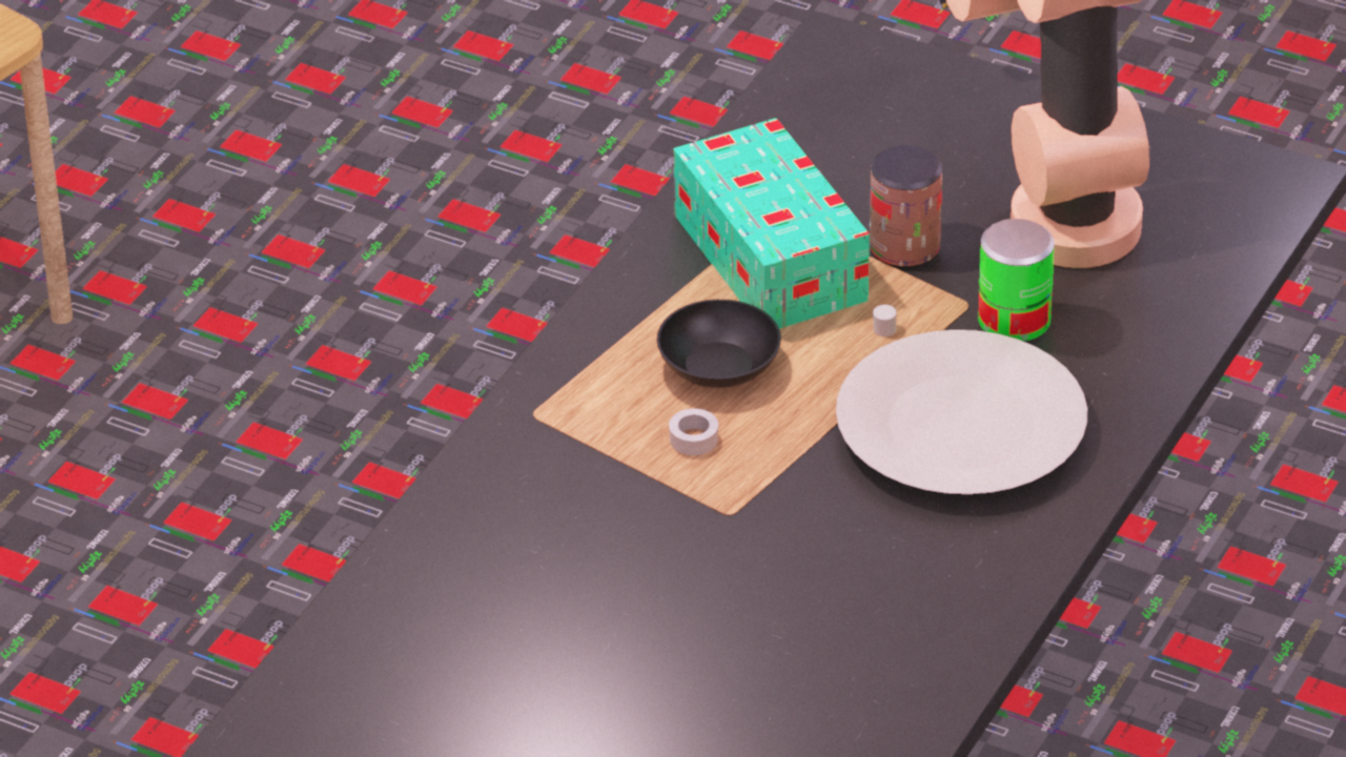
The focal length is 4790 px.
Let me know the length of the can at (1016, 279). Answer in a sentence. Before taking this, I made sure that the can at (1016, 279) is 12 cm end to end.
The longest visible dimension of the can at (1016, 279) is 12 cm.
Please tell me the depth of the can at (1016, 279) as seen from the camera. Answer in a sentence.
Measured from the camera, the can at (1016, 279) is 478 cm away.
